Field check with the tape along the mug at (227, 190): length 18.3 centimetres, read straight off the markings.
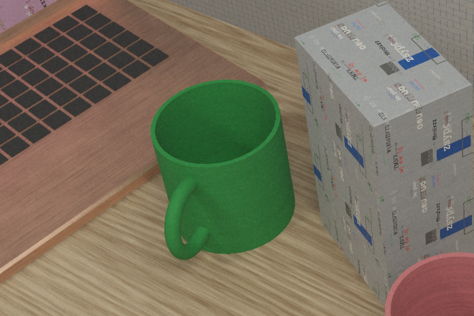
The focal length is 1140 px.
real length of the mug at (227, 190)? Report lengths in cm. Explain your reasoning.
Physical size = 18.3 cm (given)
Answer: 18.3 cm
